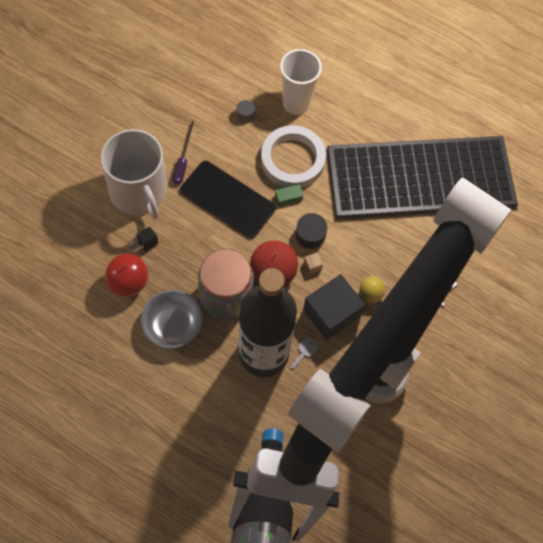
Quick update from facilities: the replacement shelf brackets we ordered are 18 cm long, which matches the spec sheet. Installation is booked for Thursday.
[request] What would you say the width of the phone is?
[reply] approximately 7 cm
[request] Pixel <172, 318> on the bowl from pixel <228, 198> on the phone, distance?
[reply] approximately 21 cm
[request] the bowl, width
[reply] approximately 9 cm
